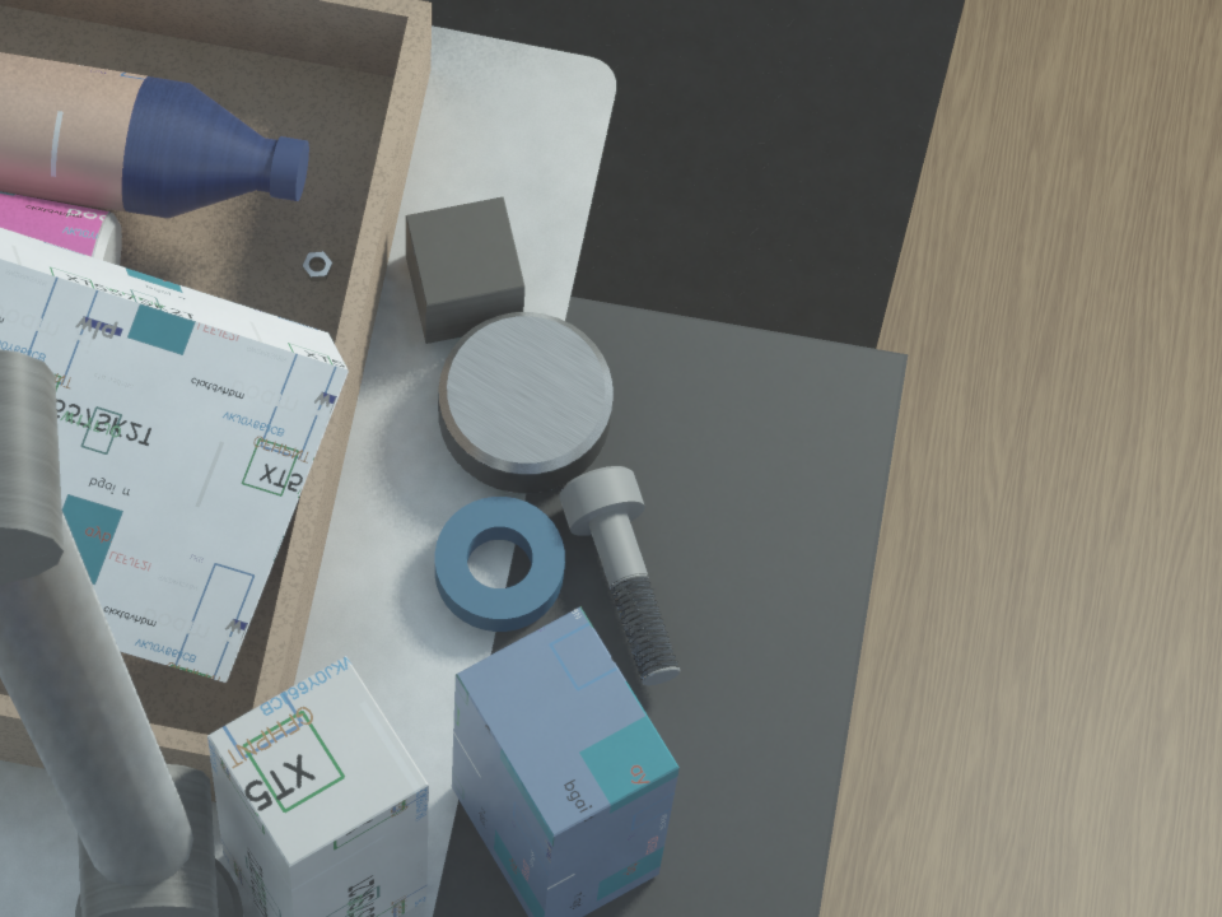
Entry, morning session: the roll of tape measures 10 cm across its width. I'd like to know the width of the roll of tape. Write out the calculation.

Actual size = 10.0 cm (as stated)
Answer: 10.0 cm
